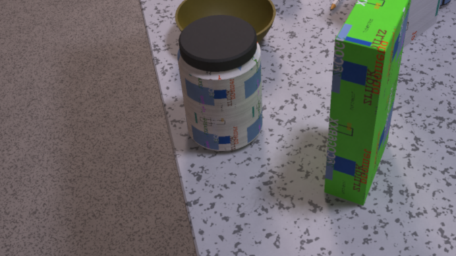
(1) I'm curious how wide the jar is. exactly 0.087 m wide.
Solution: No need to estimate: it's 0.087 m.
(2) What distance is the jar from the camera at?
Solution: 0.586 m.
